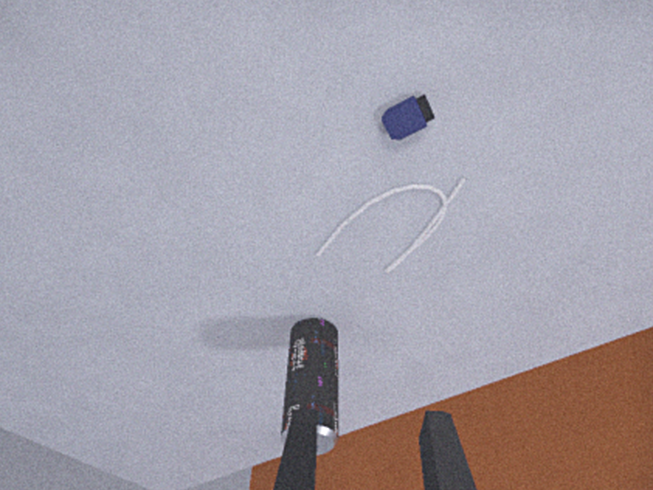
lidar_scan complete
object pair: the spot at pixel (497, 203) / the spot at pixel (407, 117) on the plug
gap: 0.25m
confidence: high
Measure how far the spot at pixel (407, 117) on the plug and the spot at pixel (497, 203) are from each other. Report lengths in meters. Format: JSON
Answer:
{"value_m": 0.25}
